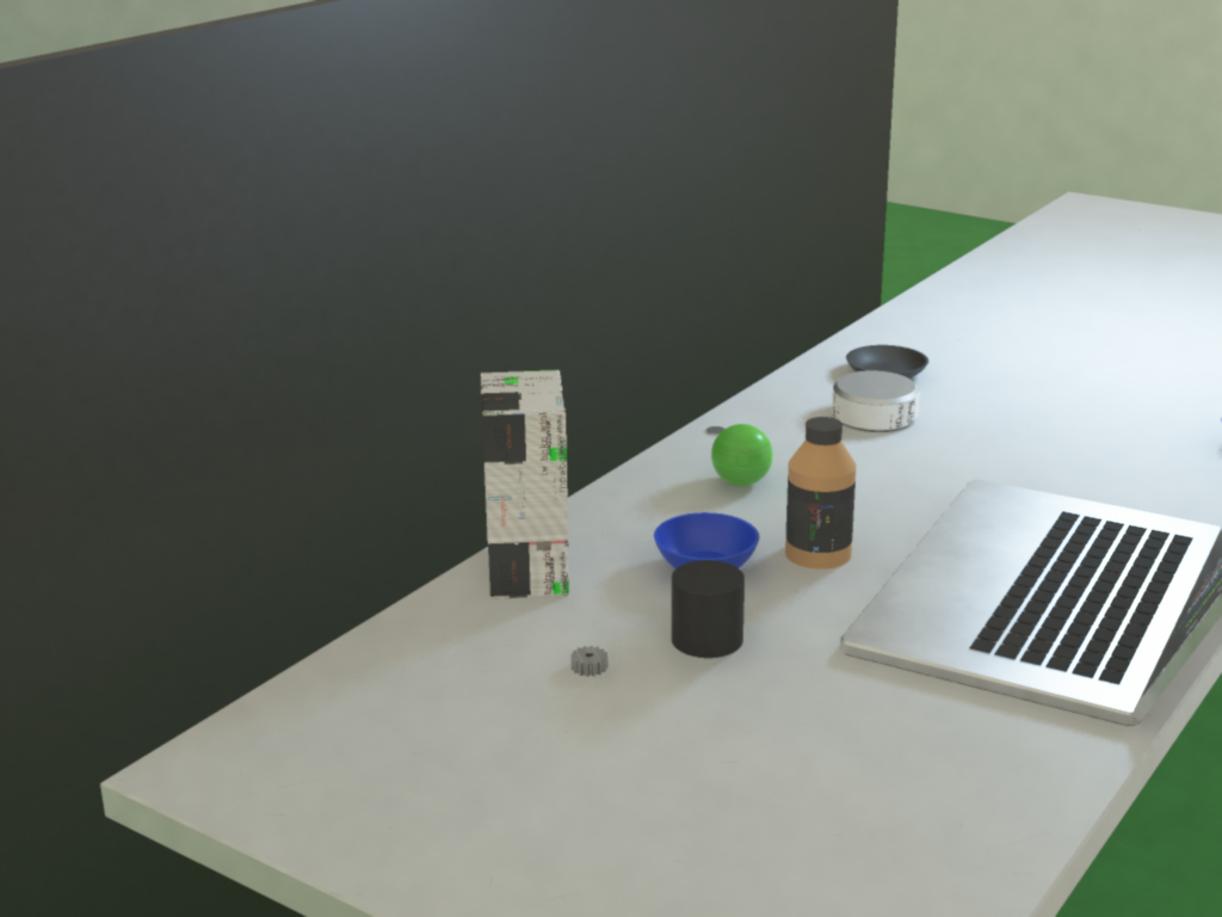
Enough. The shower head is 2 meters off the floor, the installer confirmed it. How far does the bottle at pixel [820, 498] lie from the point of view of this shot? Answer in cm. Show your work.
Actual size ≈ 12.7 cm
Edges: (818, 568), (824, 417)
Size in the image = √((824 − 818)² + (568 − 417)²) = 151 px
Focal length ≈ 1700 px
Distance = focal length × actual size ÷ size in the image = 1700 × 12.7 ÷ 151 = 143.0 cm
